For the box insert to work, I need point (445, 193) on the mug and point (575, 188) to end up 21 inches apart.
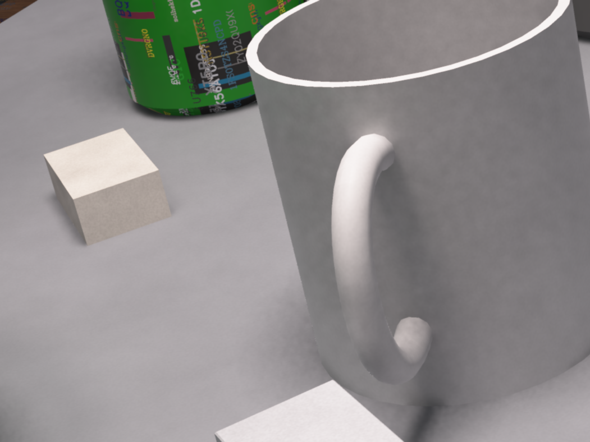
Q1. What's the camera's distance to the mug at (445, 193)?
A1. 15.8 inches

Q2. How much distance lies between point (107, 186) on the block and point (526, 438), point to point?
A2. 8.6 inches

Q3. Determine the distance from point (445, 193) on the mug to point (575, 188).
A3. 1.6 inches

